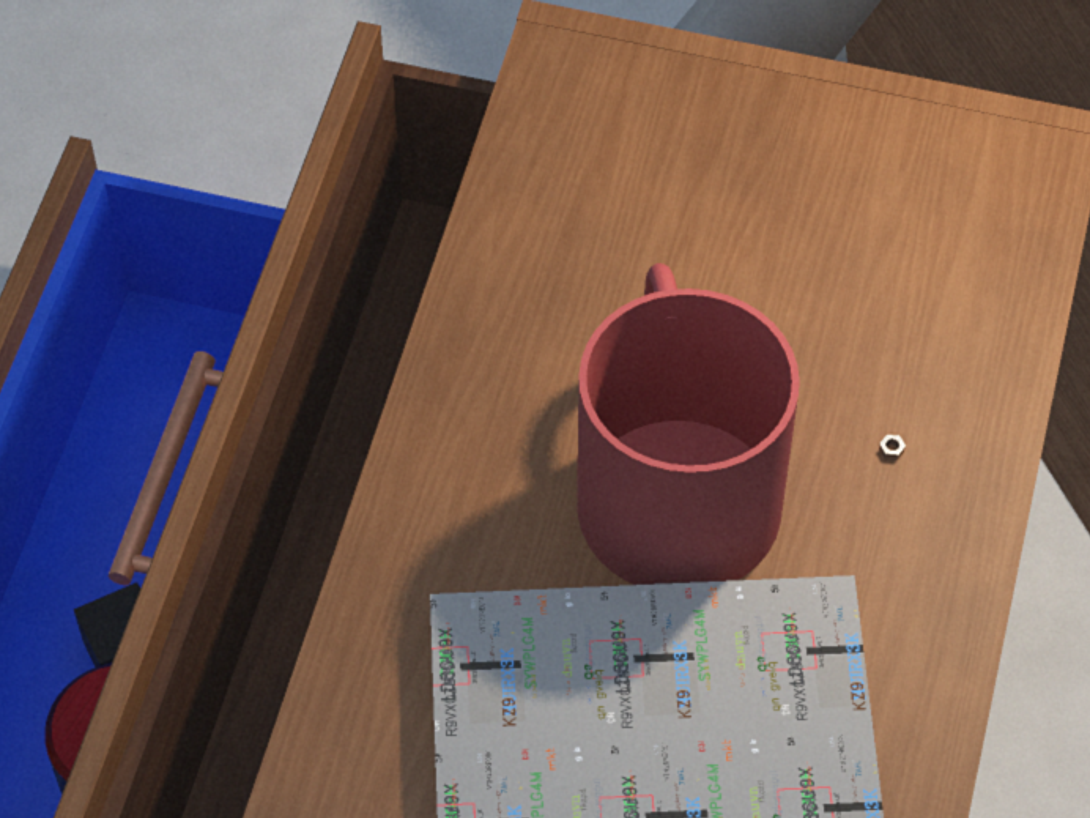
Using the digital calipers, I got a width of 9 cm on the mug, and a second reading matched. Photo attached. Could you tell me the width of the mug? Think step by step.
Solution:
Real size ≈ 9.0 cm (your figure)
No estimate is needed, so the answer is 9.0 cm.
